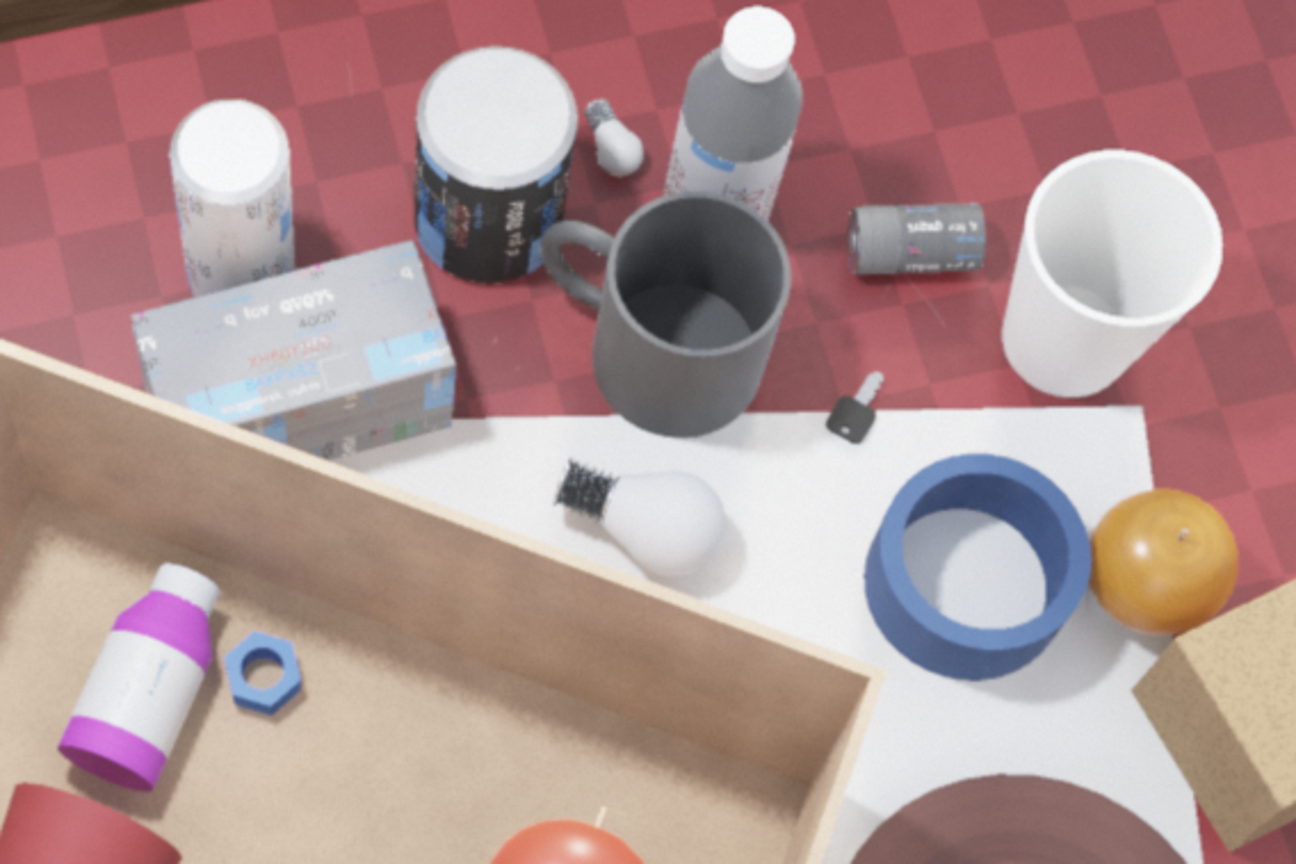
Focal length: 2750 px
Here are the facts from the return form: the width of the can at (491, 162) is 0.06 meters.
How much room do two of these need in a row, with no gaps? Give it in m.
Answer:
0.12 meters.
